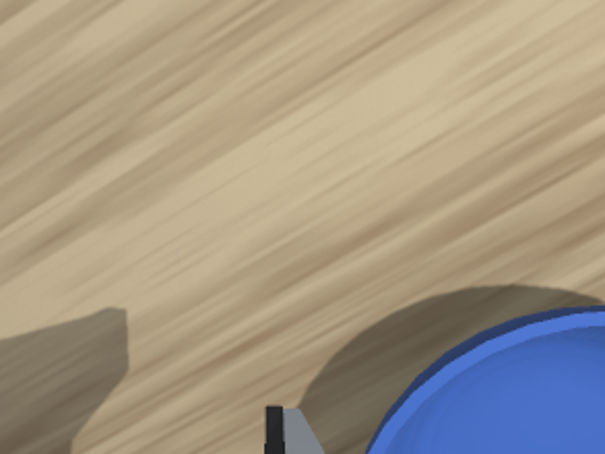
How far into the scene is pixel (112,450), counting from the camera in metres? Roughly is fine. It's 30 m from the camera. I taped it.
30 m can't be right. It looks like about 0.19 m.

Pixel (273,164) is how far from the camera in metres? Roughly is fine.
0.17 m.

